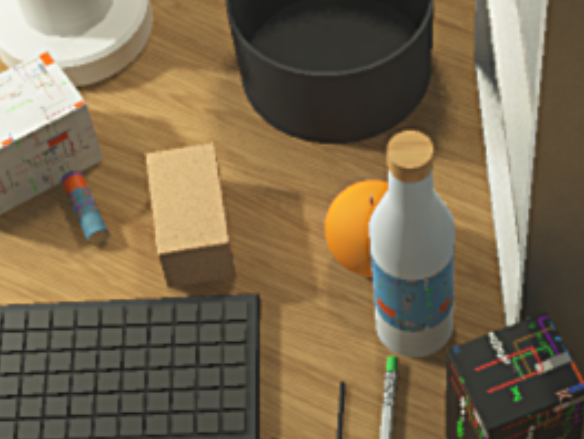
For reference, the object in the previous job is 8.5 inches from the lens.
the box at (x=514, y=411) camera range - 40.7 inches
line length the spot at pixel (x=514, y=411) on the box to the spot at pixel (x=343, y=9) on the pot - 19.5 inches
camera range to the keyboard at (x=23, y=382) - 47.7 inches
